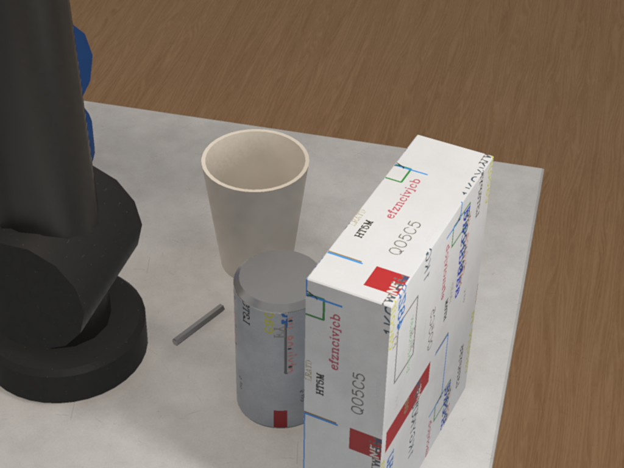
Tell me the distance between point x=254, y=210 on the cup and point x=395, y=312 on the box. ~29.4 cm.
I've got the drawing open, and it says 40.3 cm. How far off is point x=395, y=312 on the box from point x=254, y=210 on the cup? 40.3 cm.
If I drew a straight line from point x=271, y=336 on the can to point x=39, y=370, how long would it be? ~25 cm.
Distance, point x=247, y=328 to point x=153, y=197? ~41.8 cm.
